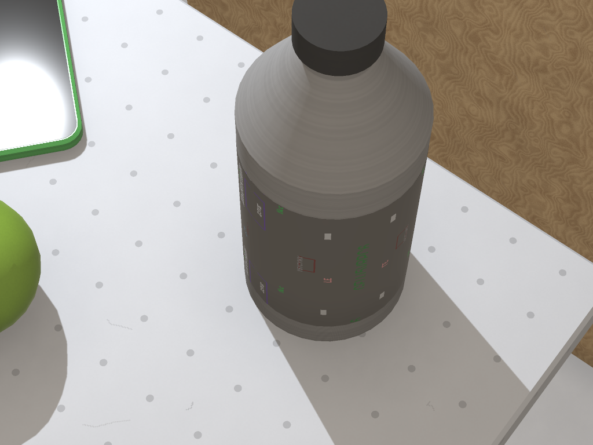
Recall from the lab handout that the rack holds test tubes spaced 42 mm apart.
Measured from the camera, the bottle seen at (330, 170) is 424 mm away.
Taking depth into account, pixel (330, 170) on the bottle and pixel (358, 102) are 26 mm apart.
